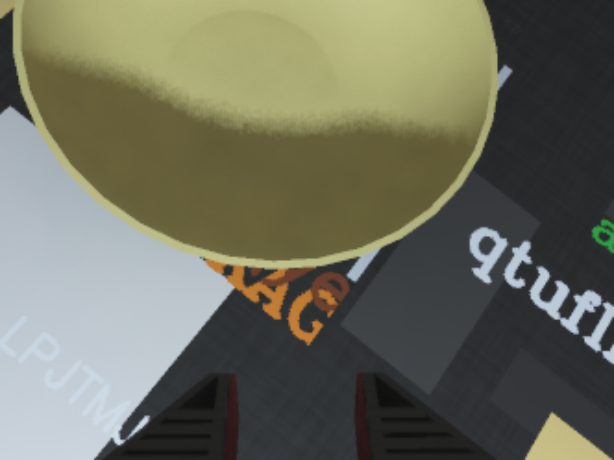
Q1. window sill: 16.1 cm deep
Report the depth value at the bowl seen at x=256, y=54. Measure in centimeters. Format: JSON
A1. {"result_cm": 34.2}

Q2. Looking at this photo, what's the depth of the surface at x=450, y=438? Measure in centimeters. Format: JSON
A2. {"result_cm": 11.4}

